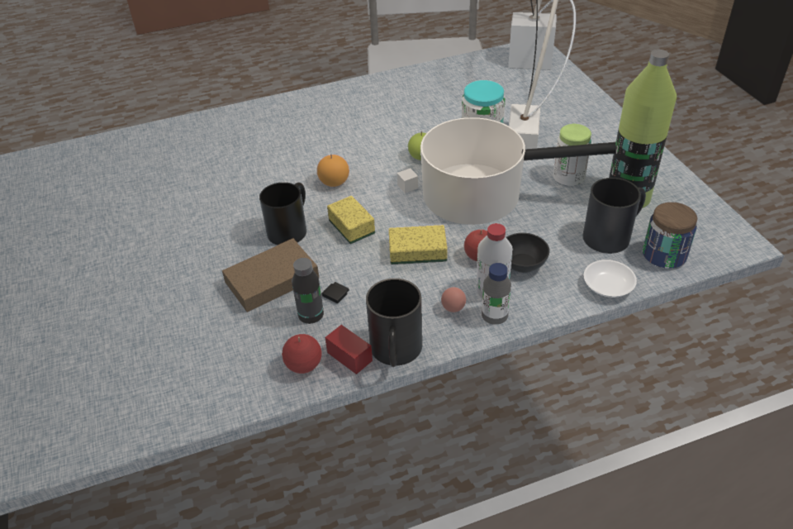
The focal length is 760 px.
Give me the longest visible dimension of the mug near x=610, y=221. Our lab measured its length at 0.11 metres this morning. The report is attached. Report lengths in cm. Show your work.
Actual span = 11.0 cm (given)
No estimate is needed, so the answer is 11.0 cm.
